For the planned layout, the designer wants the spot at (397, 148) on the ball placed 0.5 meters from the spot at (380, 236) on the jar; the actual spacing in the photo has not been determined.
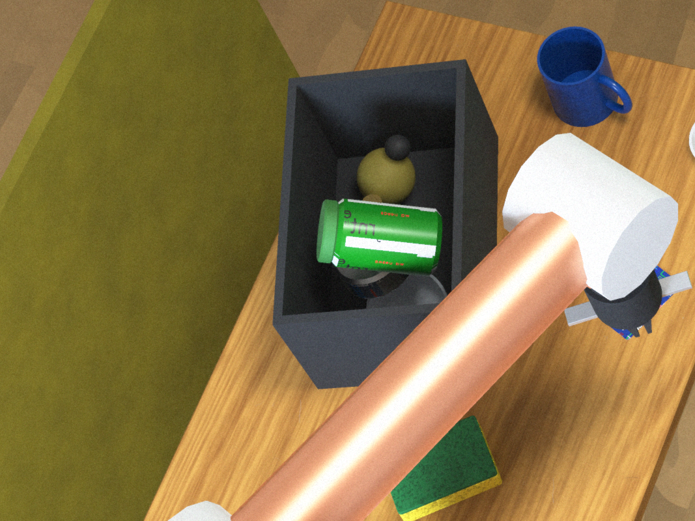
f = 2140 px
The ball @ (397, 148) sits 2.4 meters from the camera.
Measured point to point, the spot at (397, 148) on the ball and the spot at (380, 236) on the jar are 0.2 meters apart.
